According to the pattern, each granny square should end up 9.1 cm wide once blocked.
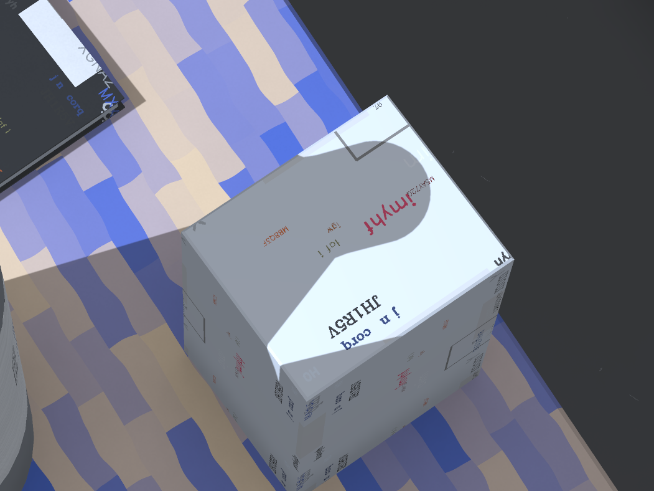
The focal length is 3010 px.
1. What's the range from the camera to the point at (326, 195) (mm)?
916 millimeters
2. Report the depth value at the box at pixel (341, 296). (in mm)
906 millimeters
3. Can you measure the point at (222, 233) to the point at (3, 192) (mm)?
160 millimeters
